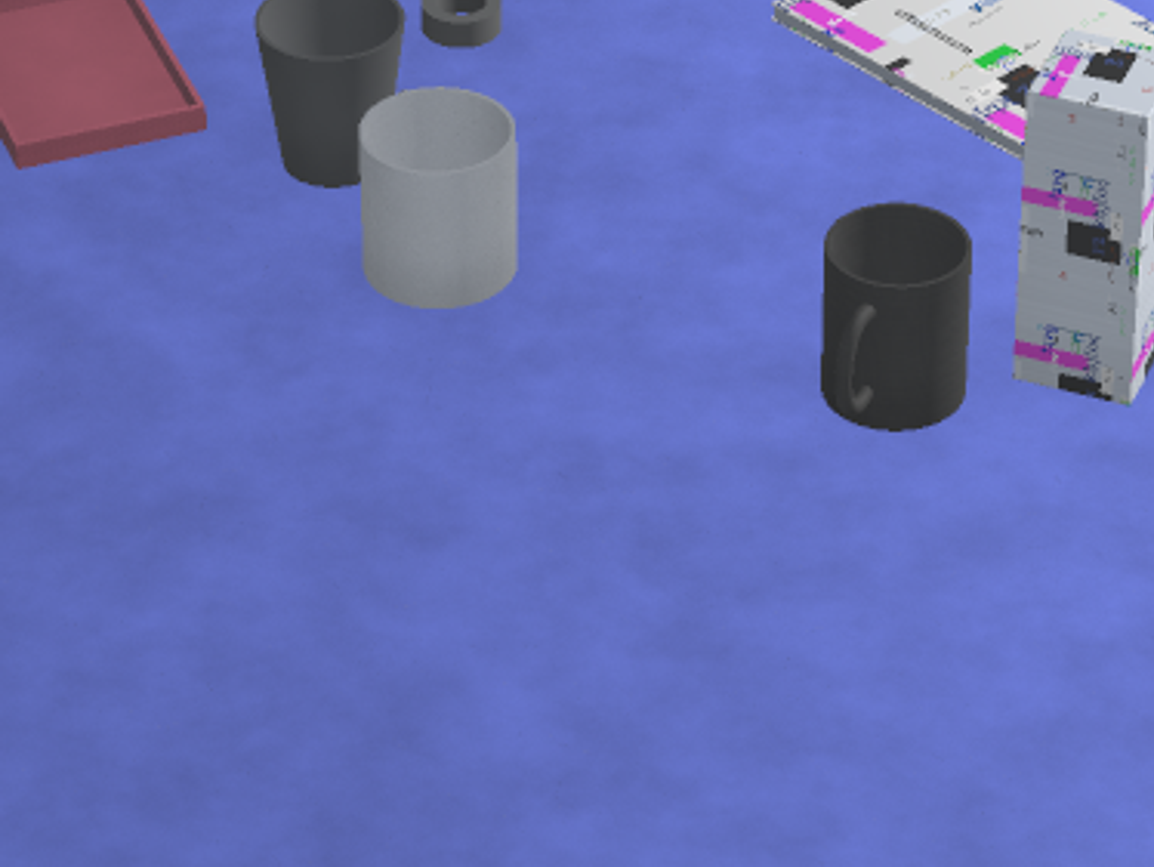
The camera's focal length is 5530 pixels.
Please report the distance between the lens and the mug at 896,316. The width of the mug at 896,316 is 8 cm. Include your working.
True size ≈ 8.0 cm, as given
Opposite edges: (825, 315), (967, 320)
Size in the image = sqrt((967 - 825)^2 + (320 - 315)^2) = 142 px
Distance = focal length * true size / size in the image = 5530 * 8.0 / 142 = 311.5 cm
